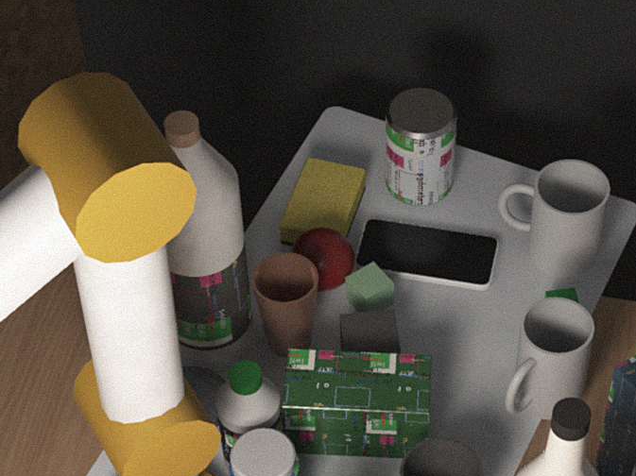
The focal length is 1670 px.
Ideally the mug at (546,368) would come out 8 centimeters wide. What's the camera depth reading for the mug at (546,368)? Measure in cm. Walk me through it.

True span ≈ 6.8 cm
Edges: (517, 352), (587, 365)
Span in pixels = √((587 − 517)² + (365 − 352)²) = 71 px
Distance from the camera = focal length × true span / span in pixels = 1670 × 6.8 / 71 = 159.9 cm
